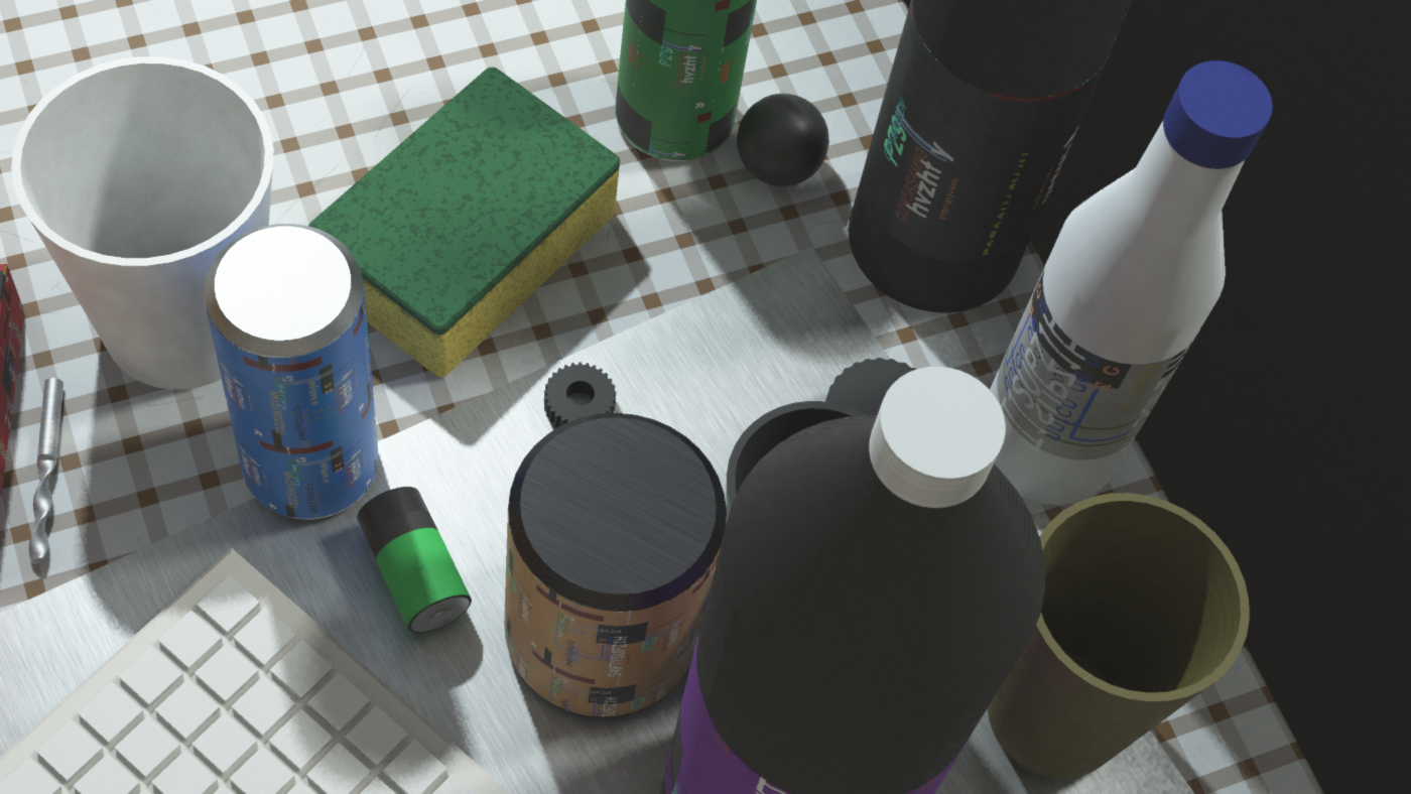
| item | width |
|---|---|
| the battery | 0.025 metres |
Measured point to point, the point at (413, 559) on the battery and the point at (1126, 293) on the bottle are 0.273 metres apart.
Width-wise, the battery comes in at 0.025 metres.
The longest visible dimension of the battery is 0.054 metres.
